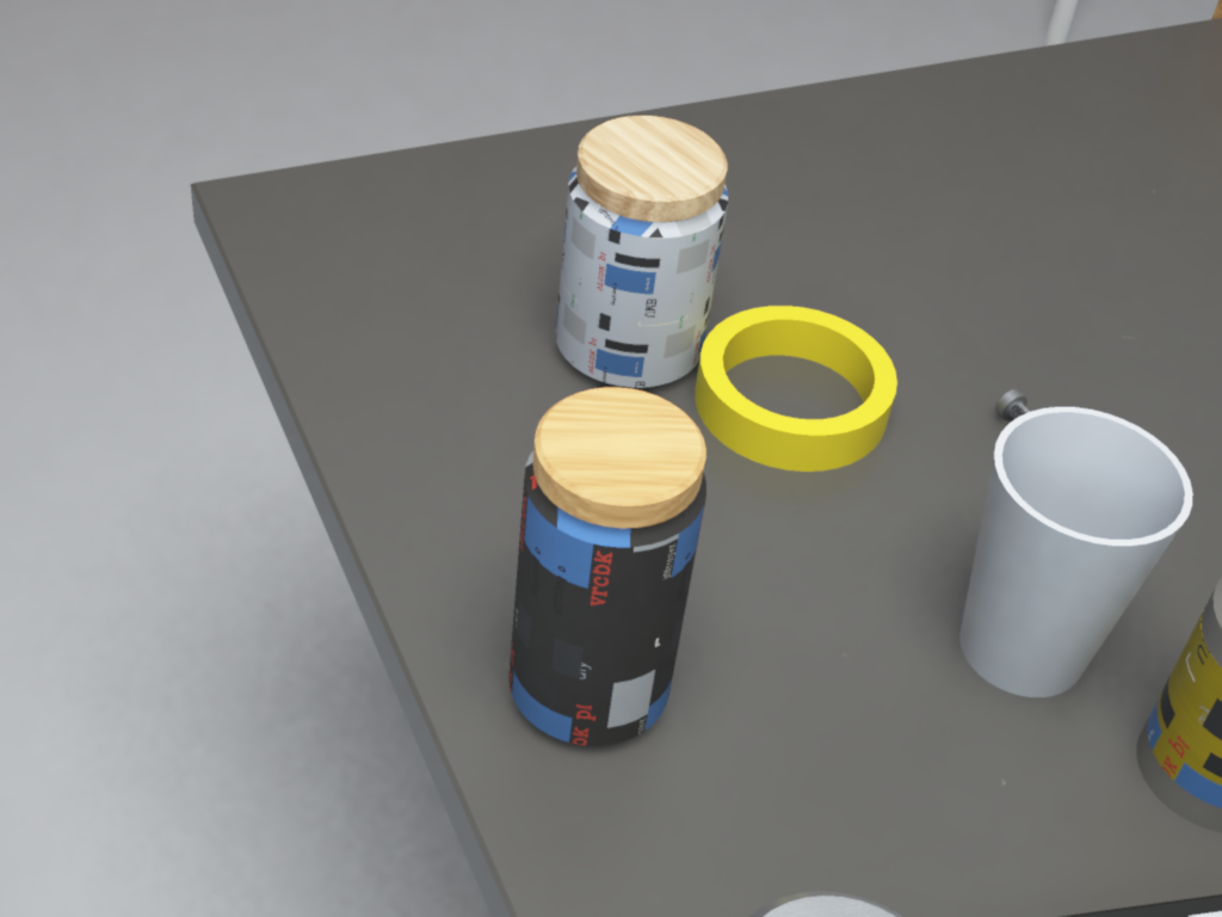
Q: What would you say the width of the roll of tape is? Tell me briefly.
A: 9.5 centimetres, roughly.
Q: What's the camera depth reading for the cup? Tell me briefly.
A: About 64.5 centimetres.
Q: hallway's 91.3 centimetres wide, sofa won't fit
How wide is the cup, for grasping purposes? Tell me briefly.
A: Probably around 6.9 centimetres.
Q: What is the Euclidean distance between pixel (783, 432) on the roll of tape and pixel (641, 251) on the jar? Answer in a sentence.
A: That's roughly 10.9 centimetres.
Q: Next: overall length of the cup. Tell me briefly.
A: Around 12.3 centimetres long.
